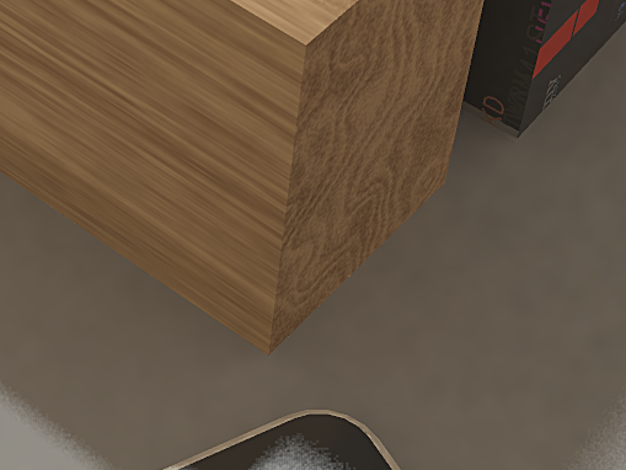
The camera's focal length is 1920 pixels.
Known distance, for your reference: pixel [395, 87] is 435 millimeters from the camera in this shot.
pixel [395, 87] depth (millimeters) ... 435
